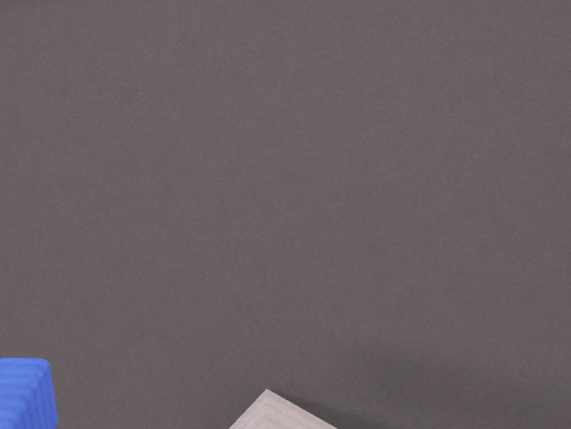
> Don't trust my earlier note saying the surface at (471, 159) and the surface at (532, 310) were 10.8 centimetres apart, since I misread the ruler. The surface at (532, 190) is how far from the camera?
approx. 15.5 centimetres
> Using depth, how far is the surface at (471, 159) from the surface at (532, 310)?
approx. 4 centimetres
